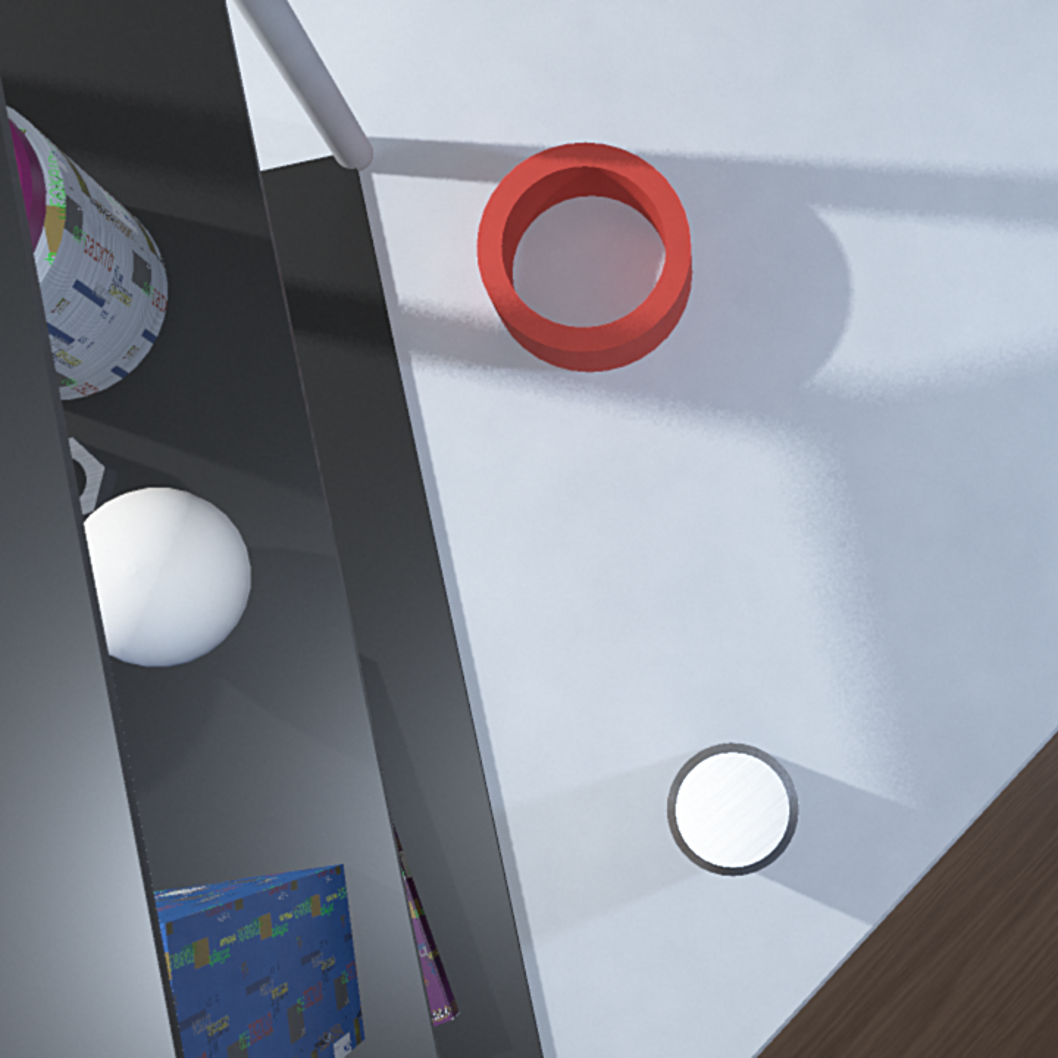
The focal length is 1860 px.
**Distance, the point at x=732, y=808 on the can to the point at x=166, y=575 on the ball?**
0.269 metres

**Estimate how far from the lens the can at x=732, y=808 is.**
0.745 metres

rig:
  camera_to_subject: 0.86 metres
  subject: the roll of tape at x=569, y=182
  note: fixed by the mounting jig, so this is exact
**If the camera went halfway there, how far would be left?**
0.43 metres

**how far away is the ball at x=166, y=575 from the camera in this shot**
0.549 metres

